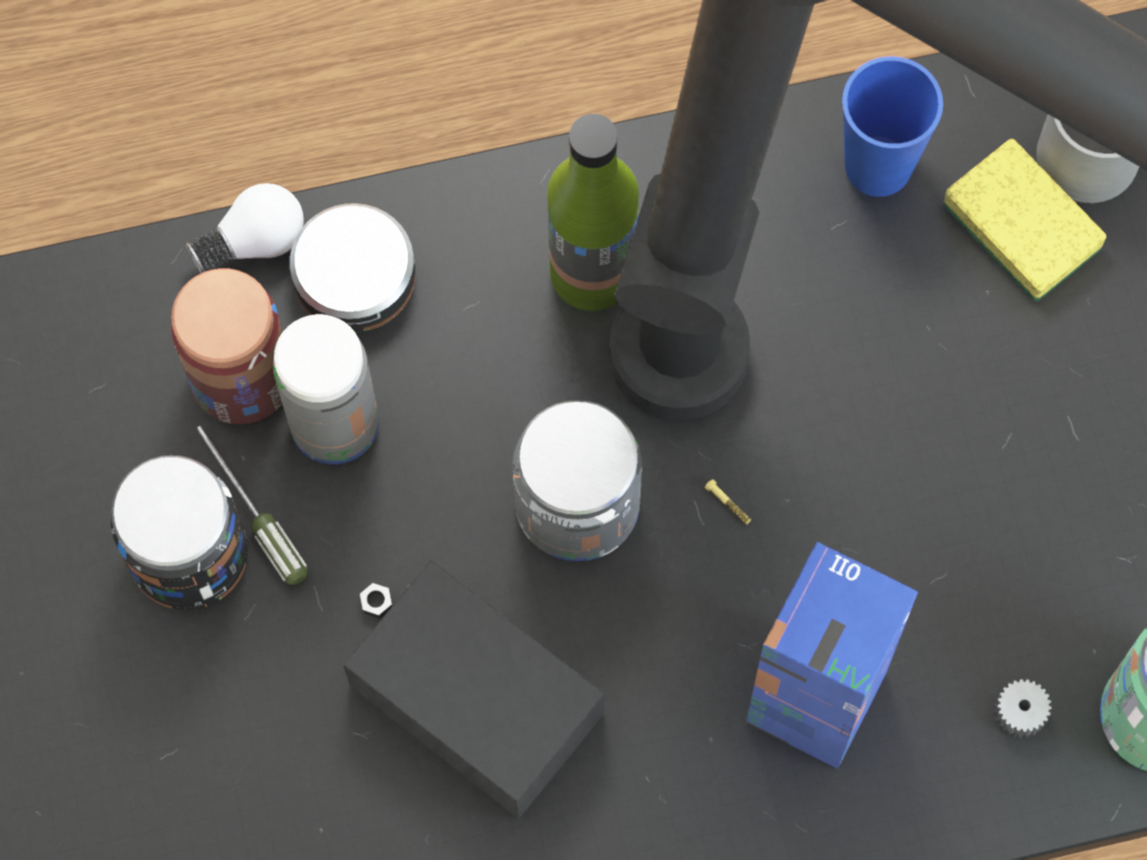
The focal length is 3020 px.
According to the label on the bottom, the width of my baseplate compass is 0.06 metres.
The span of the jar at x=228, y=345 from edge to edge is 0.07 metres.
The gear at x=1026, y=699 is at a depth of 1.99 metres.
